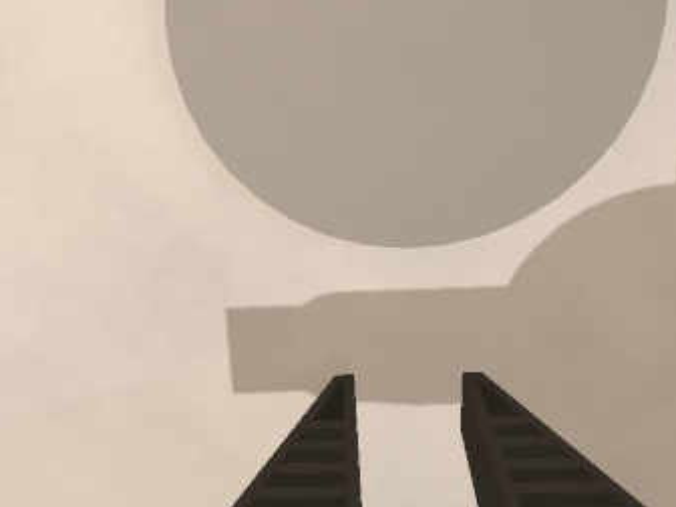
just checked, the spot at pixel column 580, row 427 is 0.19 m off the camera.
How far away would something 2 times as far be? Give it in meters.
0.38 m.
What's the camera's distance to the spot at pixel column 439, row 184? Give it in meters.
0.157 m.
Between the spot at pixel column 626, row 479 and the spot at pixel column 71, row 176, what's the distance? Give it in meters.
0.152 m.
